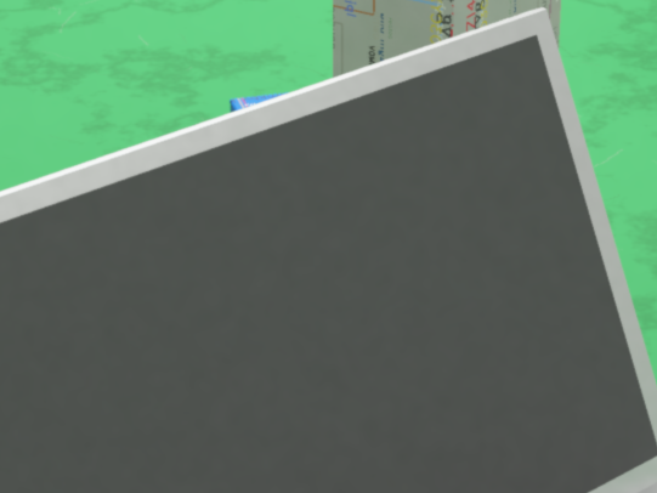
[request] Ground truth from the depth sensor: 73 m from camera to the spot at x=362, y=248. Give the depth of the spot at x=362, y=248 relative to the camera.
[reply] Roughly 73 centimetres. The 73 m figure must have the wrong number or unit.
